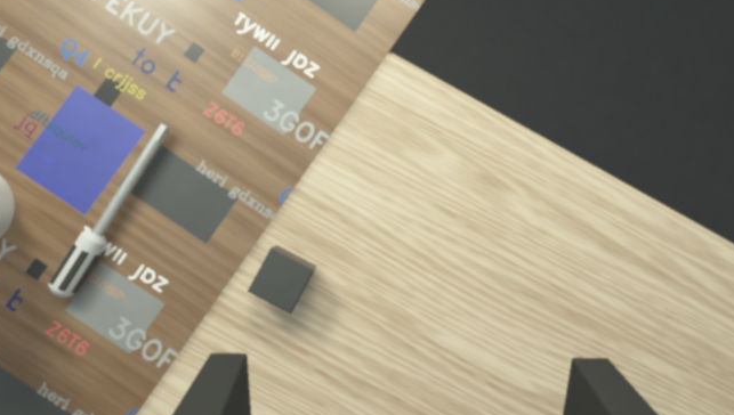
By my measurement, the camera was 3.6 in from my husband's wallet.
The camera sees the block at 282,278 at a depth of 10.4 in.
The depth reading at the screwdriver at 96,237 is 10.7 in.
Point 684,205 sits 49.2 in from the camera.
